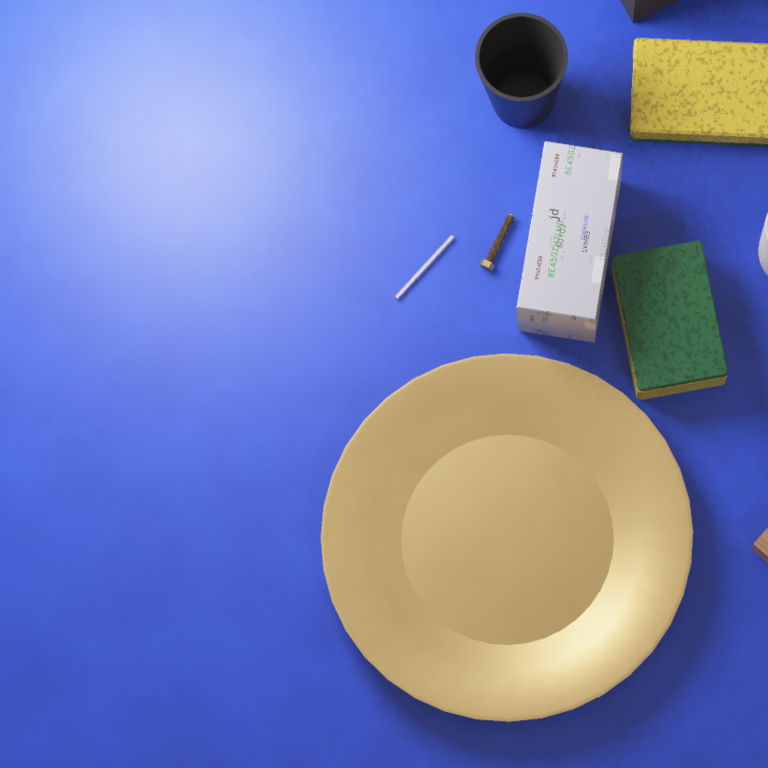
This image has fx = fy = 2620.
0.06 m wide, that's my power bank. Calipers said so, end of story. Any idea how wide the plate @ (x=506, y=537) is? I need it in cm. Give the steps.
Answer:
Distance from the camera: about 187.0 cm
Endpoints: (376, 667), (637, 407)
Span in the image = sqrt((637 - 376)^2 + (667 - 407)^2) = 368 px
Physical span = distance from the camera * span in the image / focal length = 187.0 * 368 / 2620 = 26.3 cm
